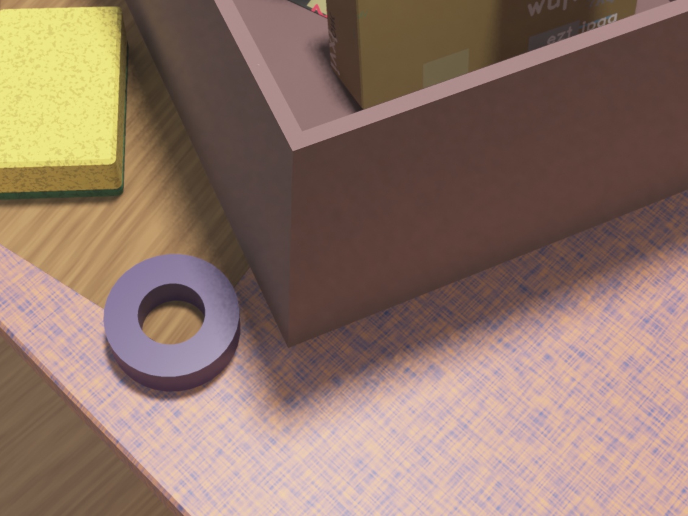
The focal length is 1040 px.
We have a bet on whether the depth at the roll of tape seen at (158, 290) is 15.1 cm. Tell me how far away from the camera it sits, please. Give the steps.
Real span ≈ 6.3 cm
Edges: (109, 343), (237, 301)
Span in pixels = √((237 − 109)² + (343 − 301)²) = 135 px
Depth = focal length × real span ÷ span in pixels = 1040 × 6.3 ÷ 135 = 48.5 cm
